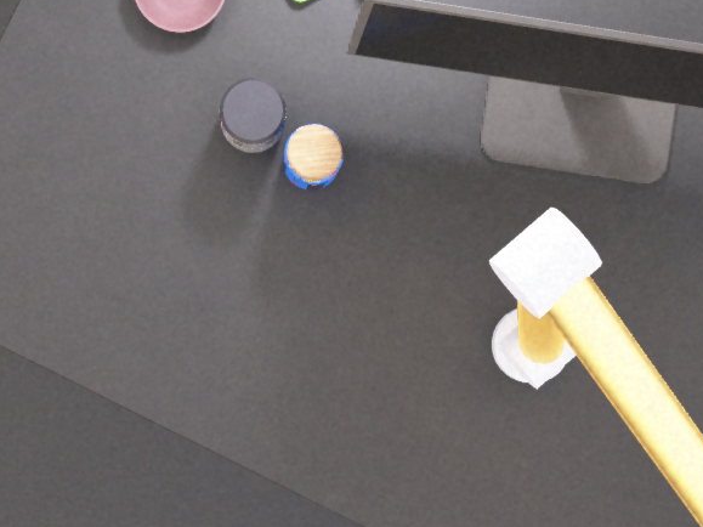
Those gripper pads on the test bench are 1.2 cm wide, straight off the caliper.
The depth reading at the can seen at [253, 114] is 213 cm.
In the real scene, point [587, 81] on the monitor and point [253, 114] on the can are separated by 37 cm, point to point.
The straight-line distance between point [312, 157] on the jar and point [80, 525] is 97 cm.
